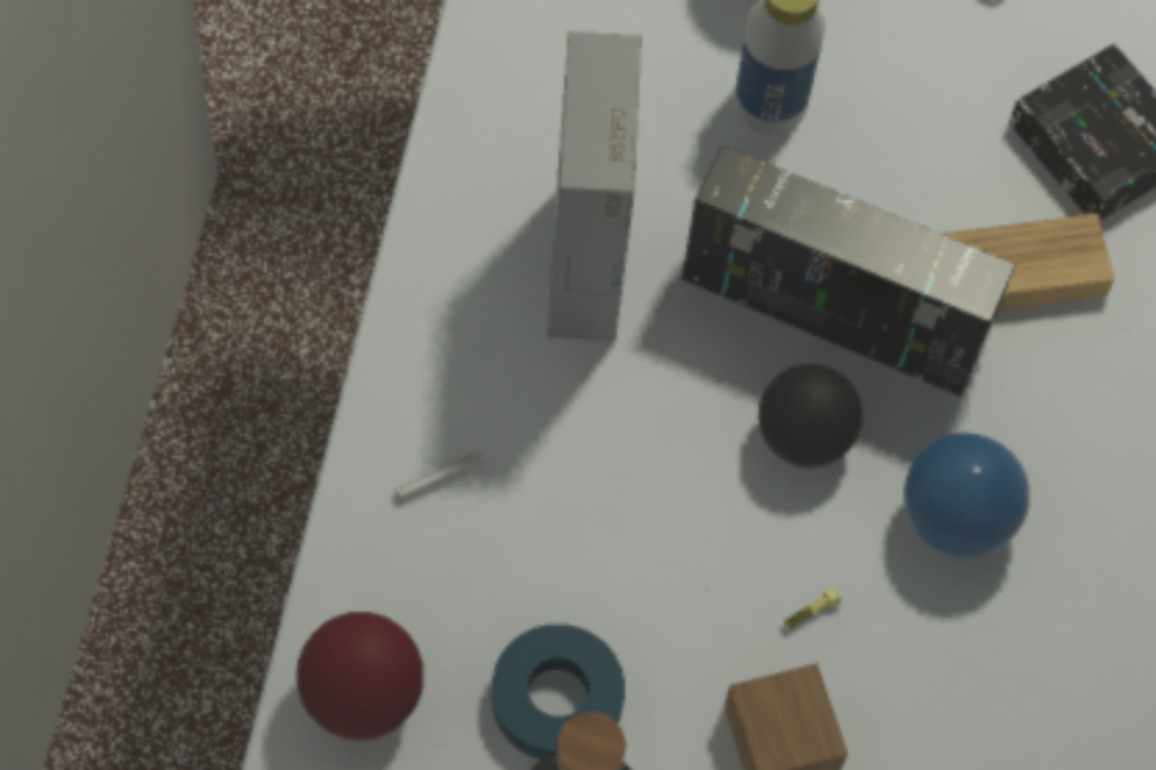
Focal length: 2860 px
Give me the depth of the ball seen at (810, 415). ~1.52 metres.
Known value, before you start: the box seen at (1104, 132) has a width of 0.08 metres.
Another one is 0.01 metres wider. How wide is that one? 0.09 metres.
